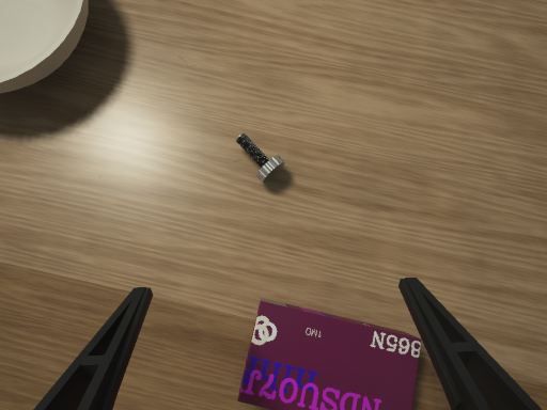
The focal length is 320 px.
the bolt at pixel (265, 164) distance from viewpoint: 192 millimeters
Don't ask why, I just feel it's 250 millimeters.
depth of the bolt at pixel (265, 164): 192 millimeters
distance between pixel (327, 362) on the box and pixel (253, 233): 84 millimeters
